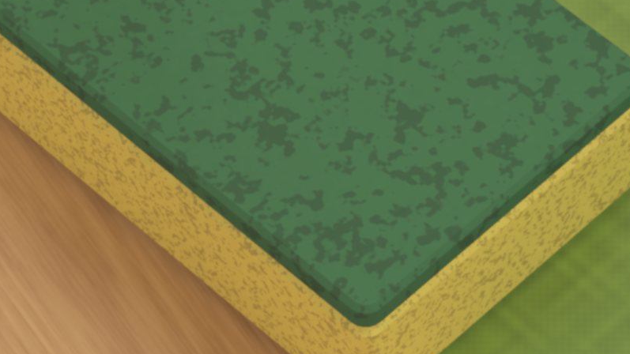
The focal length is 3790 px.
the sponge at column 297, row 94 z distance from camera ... 637mm
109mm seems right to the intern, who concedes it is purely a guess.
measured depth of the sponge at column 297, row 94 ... 637mm
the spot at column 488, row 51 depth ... 642mm
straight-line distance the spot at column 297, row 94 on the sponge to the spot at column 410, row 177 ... 25mm
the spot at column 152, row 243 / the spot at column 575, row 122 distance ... 79mm
